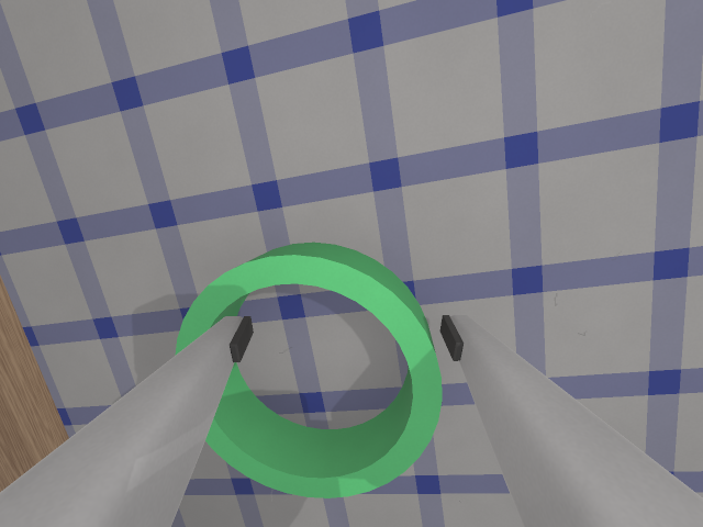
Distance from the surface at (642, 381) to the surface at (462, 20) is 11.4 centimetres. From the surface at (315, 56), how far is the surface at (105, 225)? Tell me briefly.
8.8 centimetres

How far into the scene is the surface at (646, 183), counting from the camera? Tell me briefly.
7.9 centimetres from the camera.

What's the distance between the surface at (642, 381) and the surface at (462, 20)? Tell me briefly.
11.4 centimetres

